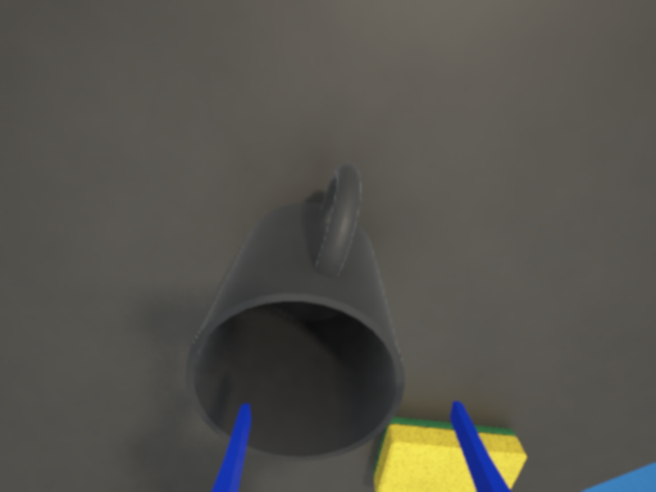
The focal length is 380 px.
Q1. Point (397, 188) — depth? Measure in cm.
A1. 22 centimetres

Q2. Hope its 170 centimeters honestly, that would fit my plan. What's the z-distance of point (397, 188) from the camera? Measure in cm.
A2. 22 centimetres

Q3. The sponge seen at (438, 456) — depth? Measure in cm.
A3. 27.5 centimetres

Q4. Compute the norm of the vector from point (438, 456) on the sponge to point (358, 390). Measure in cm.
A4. 14.1 centimetres

